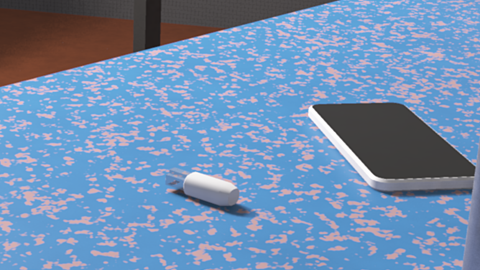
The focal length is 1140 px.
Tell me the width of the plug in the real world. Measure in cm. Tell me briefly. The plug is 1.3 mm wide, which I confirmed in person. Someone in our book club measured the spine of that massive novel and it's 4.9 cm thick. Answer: About 1.3 cm, going by the photo. Is 1.3 mm a typo?
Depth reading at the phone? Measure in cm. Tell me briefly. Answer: Around 74.4 cm.
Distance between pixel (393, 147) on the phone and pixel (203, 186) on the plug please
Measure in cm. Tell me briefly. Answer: About 15.2 cm.
